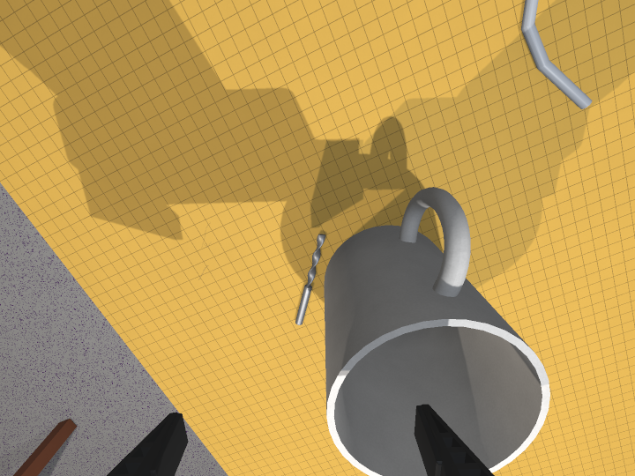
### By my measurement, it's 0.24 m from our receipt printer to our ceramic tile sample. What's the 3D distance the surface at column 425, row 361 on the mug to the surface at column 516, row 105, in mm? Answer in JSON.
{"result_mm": 166}

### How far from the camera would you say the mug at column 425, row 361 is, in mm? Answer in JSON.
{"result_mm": 210}

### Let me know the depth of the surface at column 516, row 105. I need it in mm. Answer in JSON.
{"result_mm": 195}

